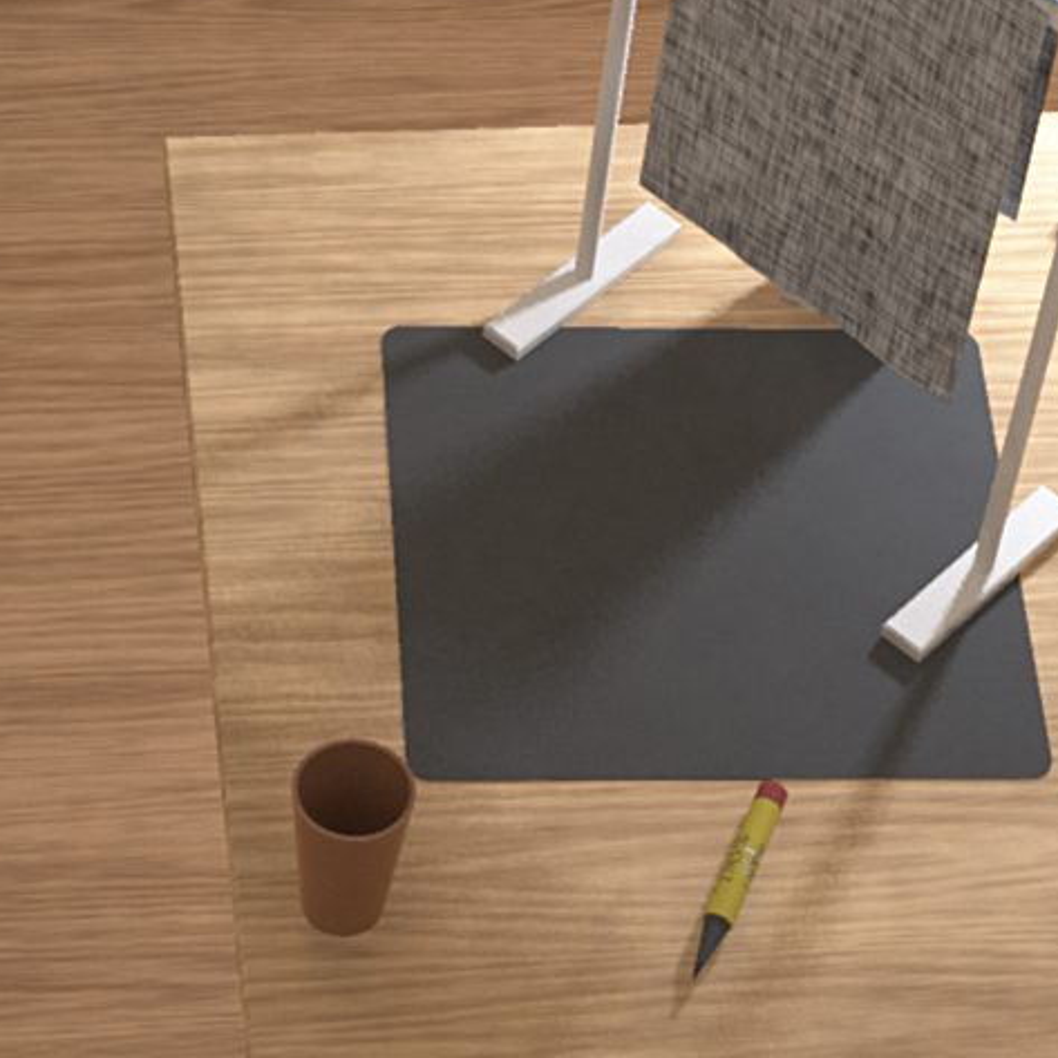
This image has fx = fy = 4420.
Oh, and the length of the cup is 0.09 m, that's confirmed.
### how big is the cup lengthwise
0.09 m

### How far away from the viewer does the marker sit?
2 m

